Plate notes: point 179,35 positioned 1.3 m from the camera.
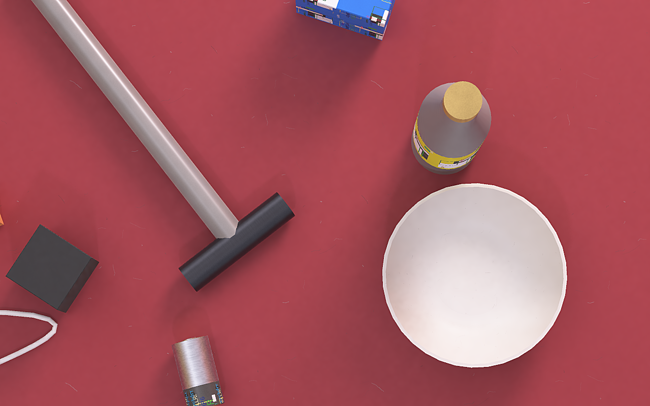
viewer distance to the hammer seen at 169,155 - 1.27 m.
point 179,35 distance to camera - 1.3 m.
